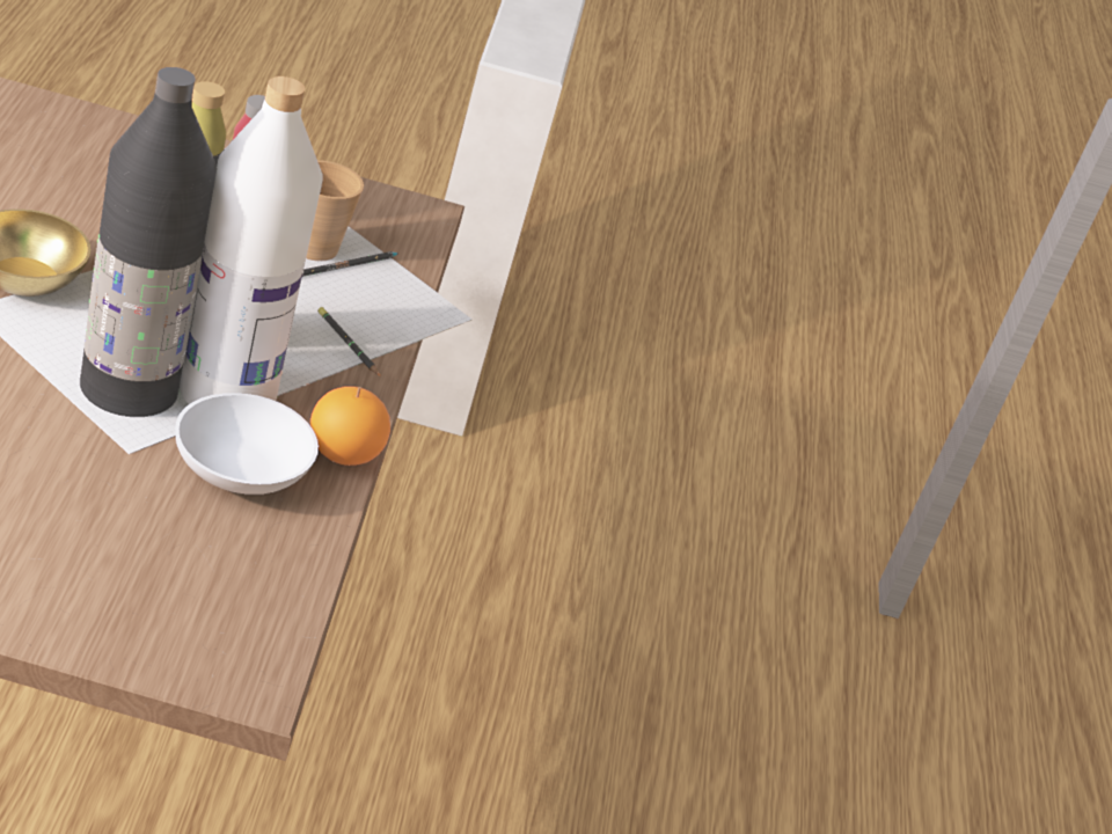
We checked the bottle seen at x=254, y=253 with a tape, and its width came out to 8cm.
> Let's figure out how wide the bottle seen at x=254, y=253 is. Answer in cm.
From what you told me, 8cm.
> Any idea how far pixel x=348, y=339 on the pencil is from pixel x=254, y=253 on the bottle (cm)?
Straight line: 24cm.
